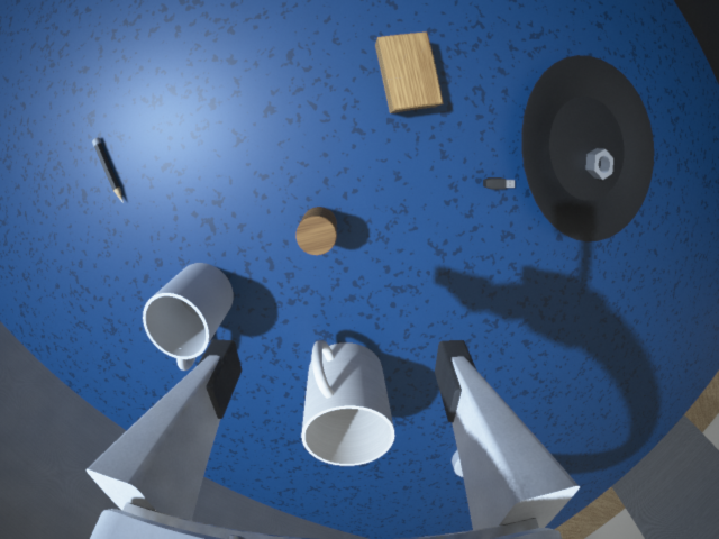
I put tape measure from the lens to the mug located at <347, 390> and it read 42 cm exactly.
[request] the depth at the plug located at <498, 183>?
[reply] 43.8 cm
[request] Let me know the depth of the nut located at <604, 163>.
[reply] 43.4 cm
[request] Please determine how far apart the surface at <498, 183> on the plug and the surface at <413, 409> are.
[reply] 42.1 cm
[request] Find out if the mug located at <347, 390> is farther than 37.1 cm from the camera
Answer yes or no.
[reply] yes
